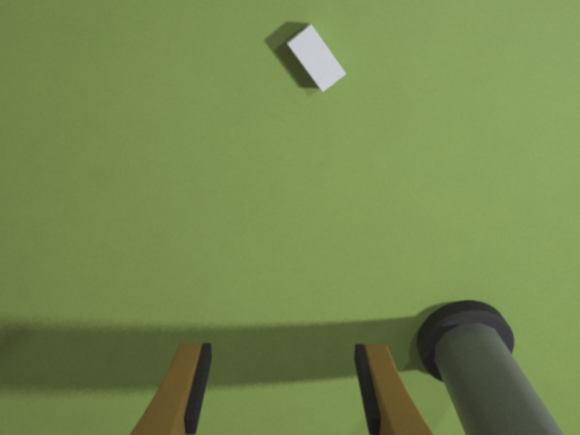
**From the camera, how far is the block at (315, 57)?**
35.9 centimeters.

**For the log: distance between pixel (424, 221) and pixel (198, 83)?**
22.7 centimeters.

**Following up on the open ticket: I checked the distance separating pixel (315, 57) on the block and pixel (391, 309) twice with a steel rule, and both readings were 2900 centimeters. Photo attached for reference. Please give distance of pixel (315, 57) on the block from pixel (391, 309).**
About 24.8 centimeters, going by the photo. Is 2900 centimeters a typo?

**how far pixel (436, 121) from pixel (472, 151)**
4.2 centimeters.

